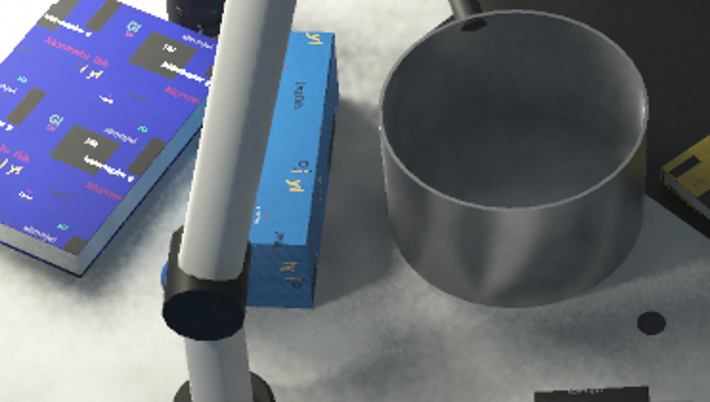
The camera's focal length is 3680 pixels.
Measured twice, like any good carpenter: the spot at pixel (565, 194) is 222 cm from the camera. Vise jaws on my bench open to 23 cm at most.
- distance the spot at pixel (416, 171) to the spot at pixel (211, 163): 34 cm
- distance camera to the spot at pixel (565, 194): 222 cm
